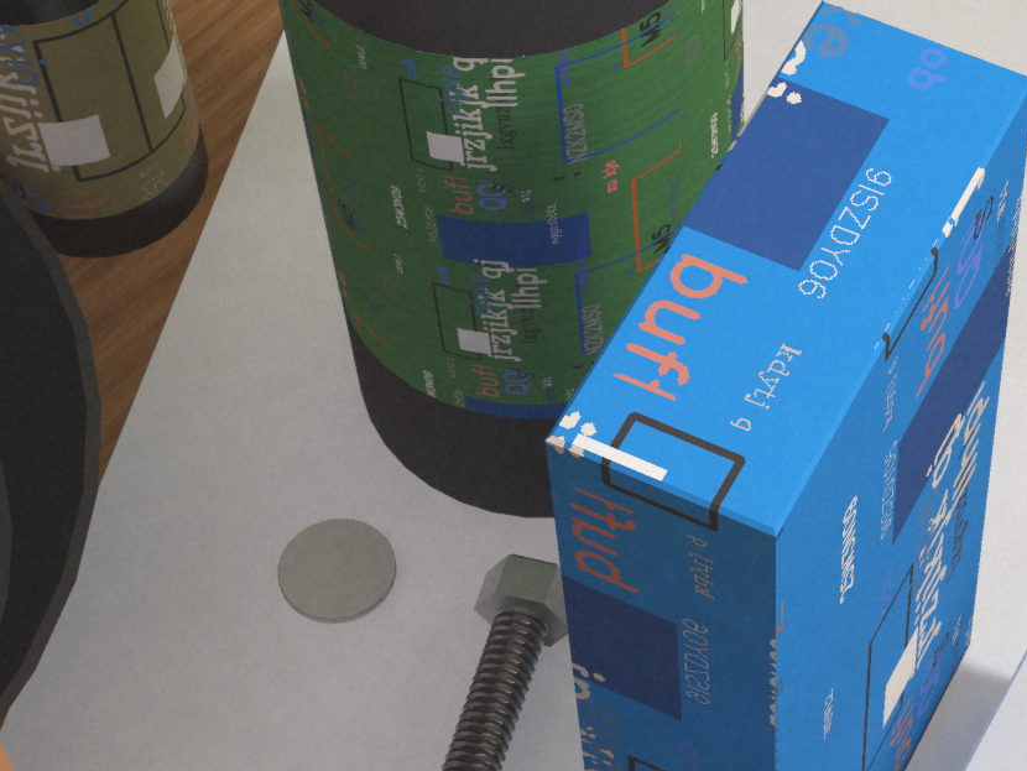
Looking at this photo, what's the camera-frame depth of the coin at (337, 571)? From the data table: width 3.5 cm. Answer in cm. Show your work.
Real size ≈ 3.5 cm (your figure)
Edge pixels: (279, 571), (395, 571)
Size in the image = 395 - 279 = 116 px
Focal length ≈ 2980 px
Depth = focal length * real size / size in the image = 2980 * 3.5 / 116 = 89.9 cm
